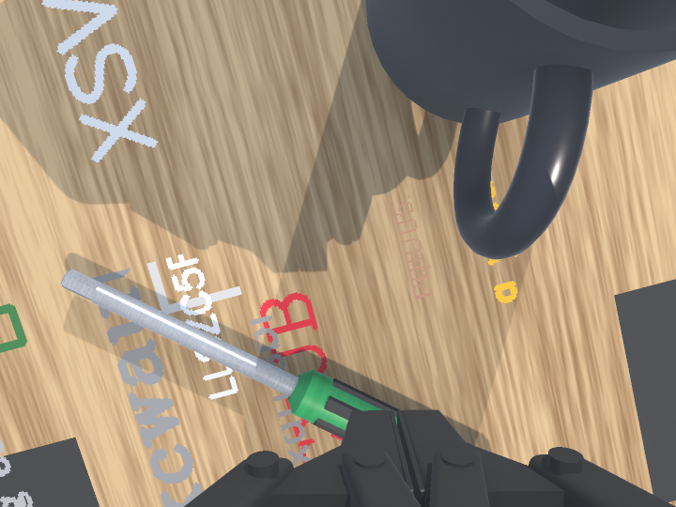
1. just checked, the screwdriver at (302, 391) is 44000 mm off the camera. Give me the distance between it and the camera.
That 44000 mm doesn't fit this picture. I'd estimate 152 mm.
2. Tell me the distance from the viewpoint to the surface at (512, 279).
Approx. 165 mm.
